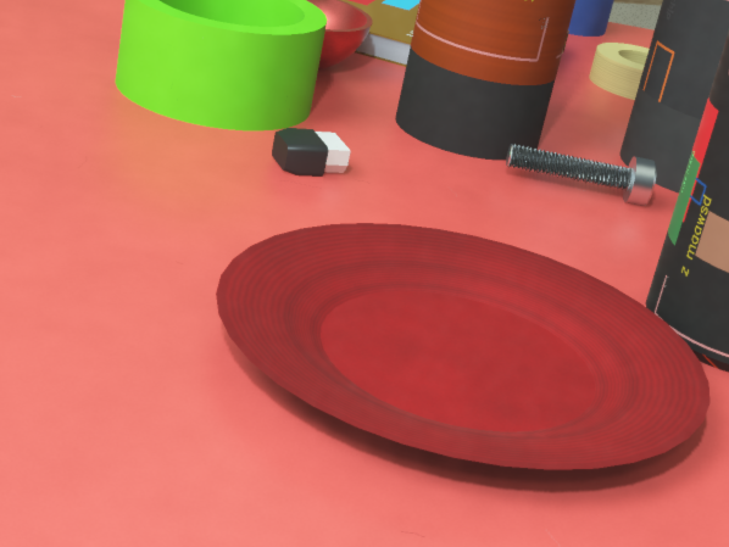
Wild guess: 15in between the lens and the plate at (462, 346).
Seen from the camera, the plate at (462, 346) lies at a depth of 20.2in.
